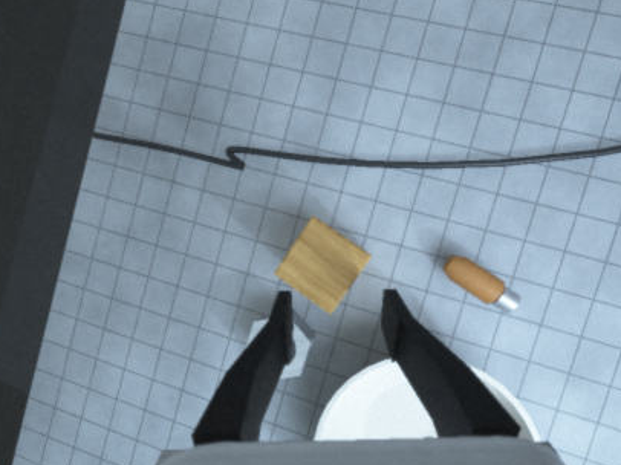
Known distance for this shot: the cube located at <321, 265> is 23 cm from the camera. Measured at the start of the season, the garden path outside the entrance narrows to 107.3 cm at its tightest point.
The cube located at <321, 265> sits 23 cm from the camera.
